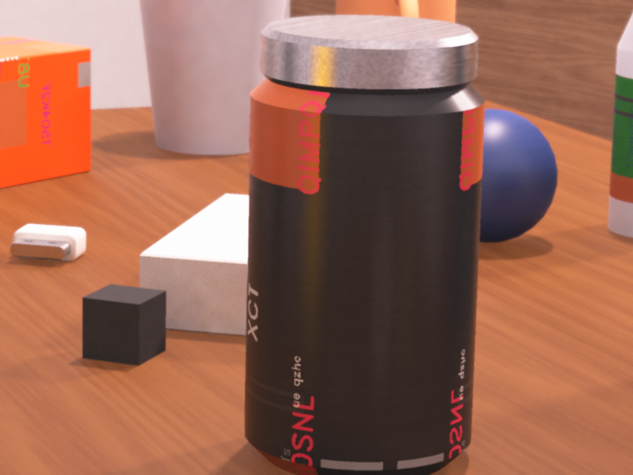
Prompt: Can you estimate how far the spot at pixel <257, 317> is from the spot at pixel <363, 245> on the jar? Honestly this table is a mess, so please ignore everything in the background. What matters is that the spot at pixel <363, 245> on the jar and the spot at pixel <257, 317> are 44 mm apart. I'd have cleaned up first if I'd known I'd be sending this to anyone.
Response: 44 mm.

